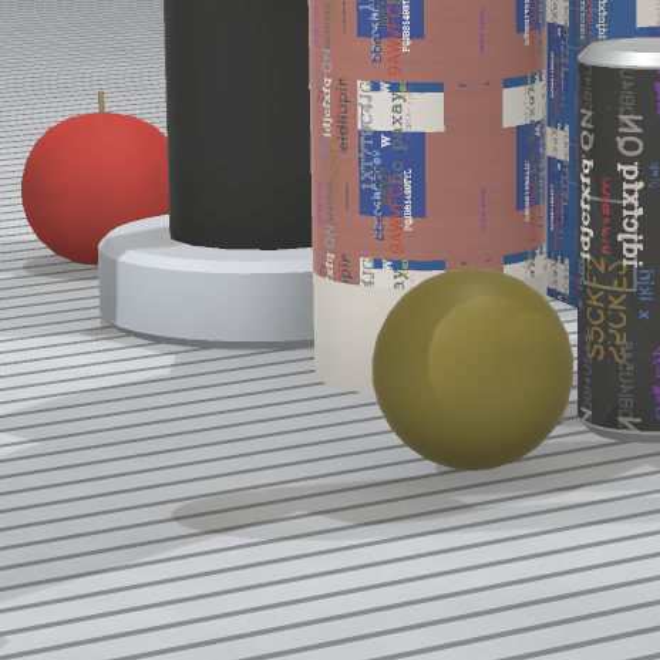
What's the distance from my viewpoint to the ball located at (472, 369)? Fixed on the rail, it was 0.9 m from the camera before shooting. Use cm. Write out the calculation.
Depth ≈ 90.0 cm (given)
Answer: 90.0 cm
